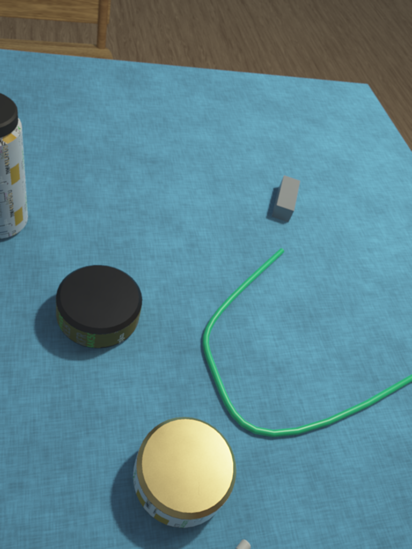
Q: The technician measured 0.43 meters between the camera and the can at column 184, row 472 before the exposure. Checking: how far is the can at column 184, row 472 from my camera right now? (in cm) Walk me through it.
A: Depth ~ 43.0 cm (from the question)
No estimate is needed, so the answer is 43.0 cm.
